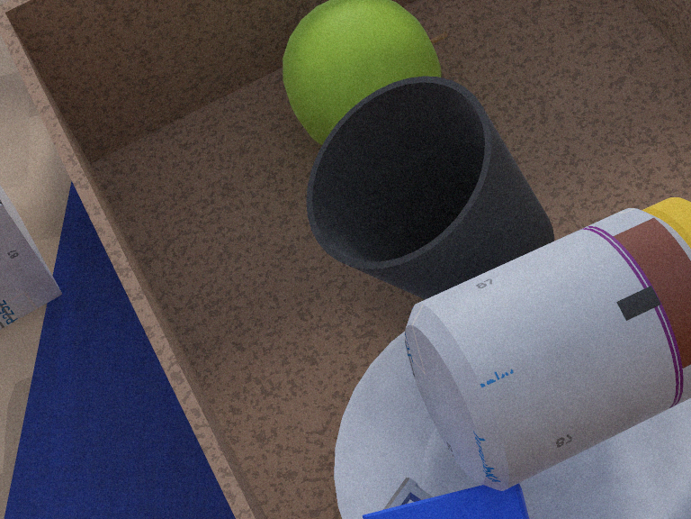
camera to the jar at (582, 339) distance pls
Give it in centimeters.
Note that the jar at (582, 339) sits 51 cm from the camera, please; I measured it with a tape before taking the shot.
51 cm
